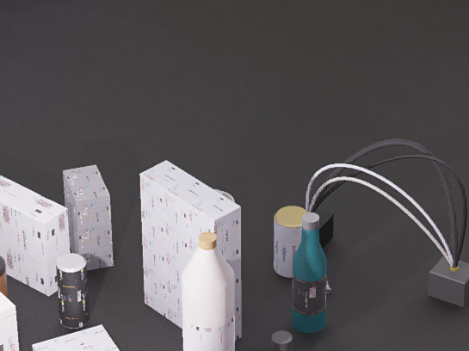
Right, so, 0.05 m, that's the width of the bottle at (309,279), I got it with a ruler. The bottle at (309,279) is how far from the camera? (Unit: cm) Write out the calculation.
Real size = 5.0 cm (given)
Edges: (292, 272), (326, 273)
Size in the image = √((326 - 292)² + (273 - 272)²) = 34 px
Focal length ≈ 2240 px
Depth = focal length × real size / size in the image = 2240 × 5.0 / 34 = 329.4 cm
